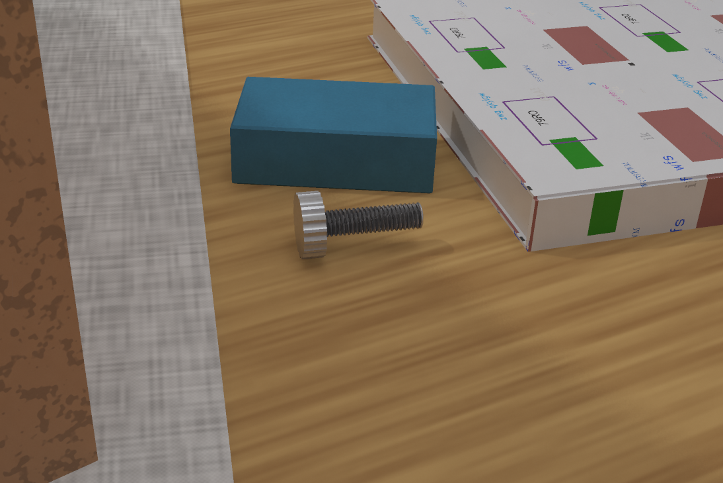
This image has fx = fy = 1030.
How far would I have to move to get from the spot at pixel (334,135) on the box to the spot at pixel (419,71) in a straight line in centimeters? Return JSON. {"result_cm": 8}
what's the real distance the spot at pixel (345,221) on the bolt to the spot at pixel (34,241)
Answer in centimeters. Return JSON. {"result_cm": 12}
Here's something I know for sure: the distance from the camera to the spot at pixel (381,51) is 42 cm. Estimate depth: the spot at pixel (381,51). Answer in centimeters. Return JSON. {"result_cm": 42}
